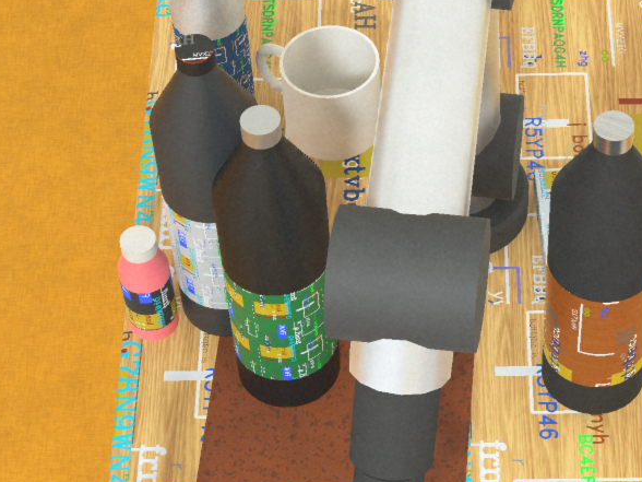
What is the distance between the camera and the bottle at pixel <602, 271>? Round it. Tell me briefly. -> 5 ft or so.
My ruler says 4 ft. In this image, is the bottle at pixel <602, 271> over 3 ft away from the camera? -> Yep
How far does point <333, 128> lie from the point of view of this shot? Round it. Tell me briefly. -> The camera is 5 ft from point <333, 128>.
